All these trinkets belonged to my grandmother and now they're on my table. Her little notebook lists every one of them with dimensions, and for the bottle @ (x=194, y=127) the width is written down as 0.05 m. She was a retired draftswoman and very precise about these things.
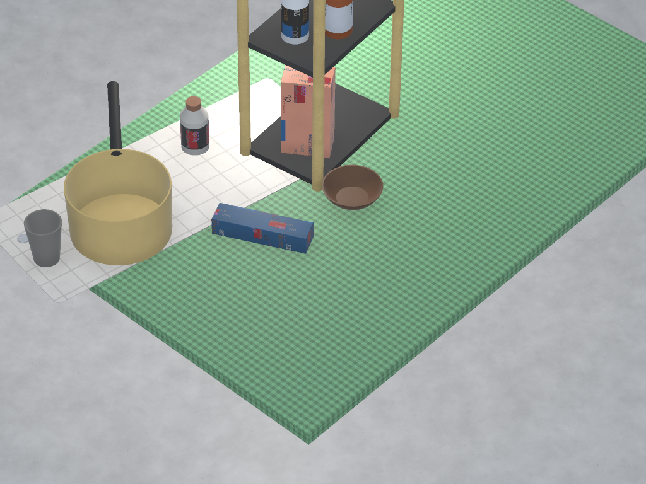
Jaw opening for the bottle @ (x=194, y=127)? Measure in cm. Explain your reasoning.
Physical span ≈ 5.0 cm, as given
No estimate is needed, so the answer is 5.0 cm.
